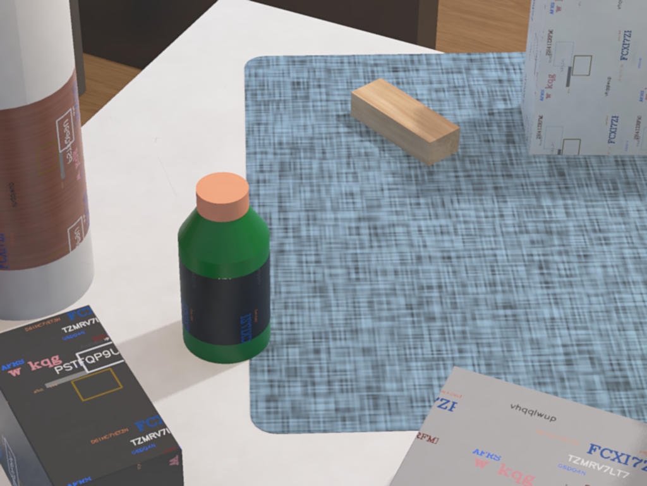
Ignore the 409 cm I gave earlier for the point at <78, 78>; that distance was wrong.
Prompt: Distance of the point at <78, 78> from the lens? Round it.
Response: It's 248 cm away.

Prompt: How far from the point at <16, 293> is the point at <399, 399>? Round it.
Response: Close to 24 cm.

